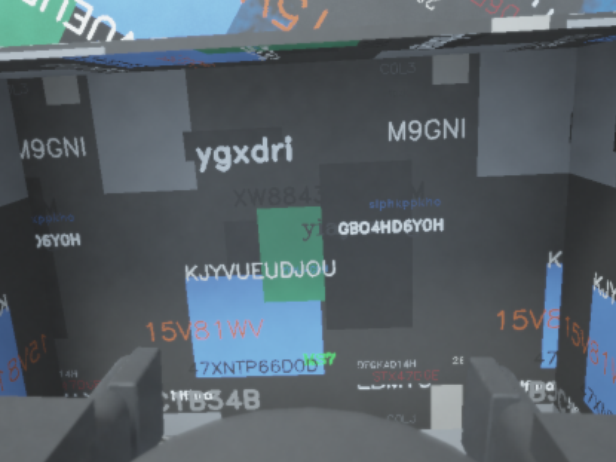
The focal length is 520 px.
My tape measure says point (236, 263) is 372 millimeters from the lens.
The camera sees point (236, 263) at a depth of 372 millimeters.
